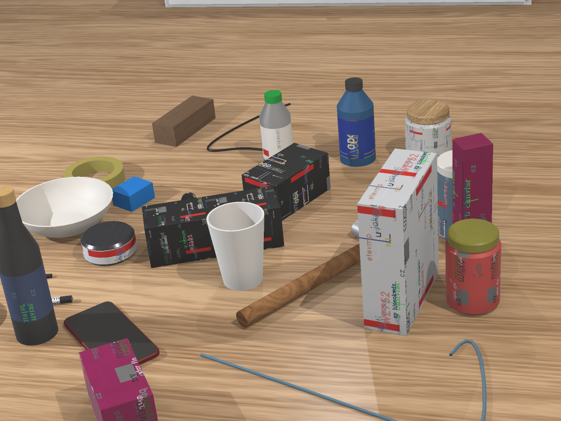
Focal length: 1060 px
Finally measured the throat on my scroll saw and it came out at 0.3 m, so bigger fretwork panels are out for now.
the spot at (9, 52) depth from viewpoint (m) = 2.5
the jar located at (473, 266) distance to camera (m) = 1.4
